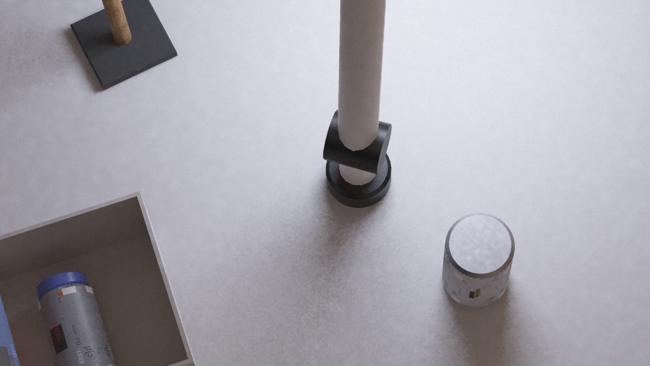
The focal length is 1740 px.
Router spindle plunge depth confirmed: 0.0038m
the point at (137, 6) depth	2.07m
